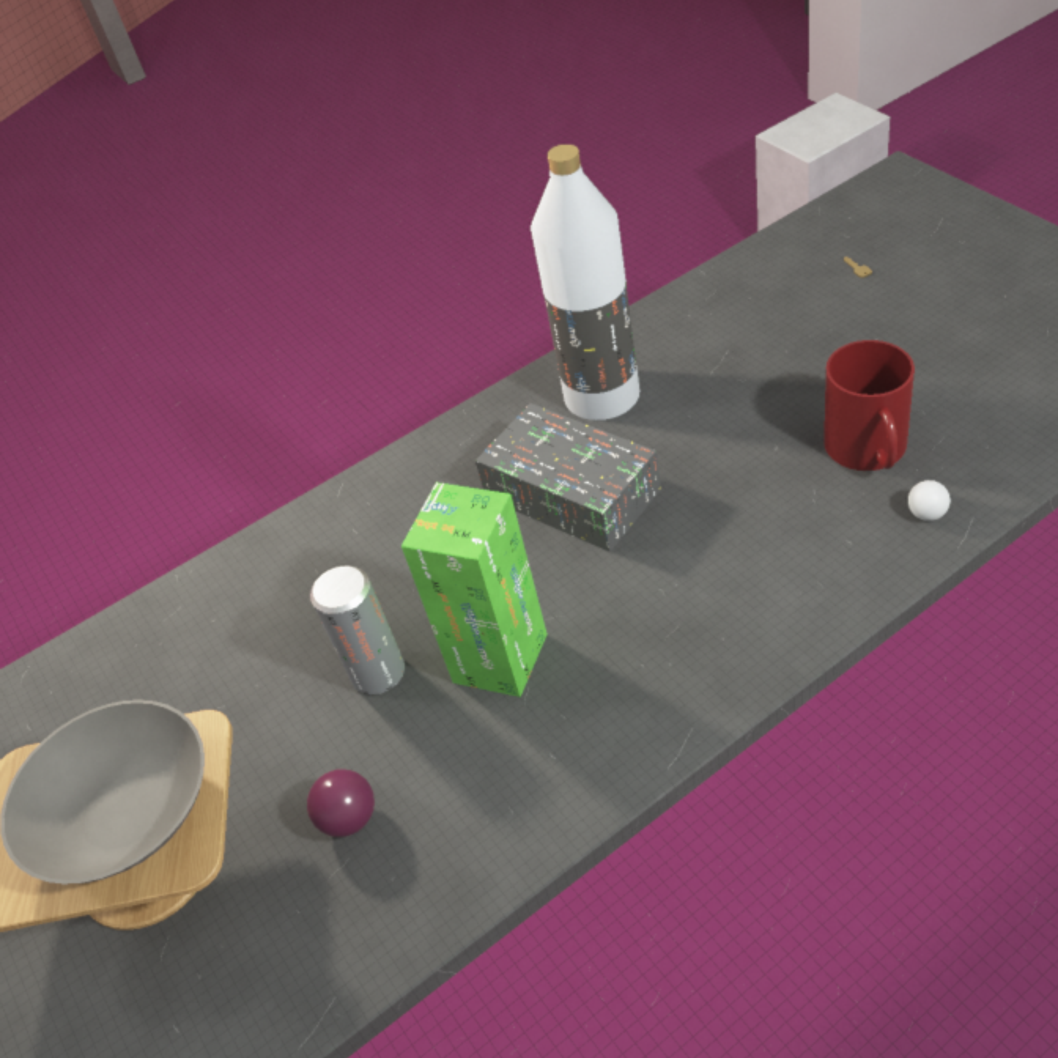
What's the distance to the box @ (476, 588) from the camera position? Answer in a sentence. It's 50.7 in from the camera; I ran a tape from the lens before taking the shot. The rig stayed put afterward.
The answer is 50.7 in.
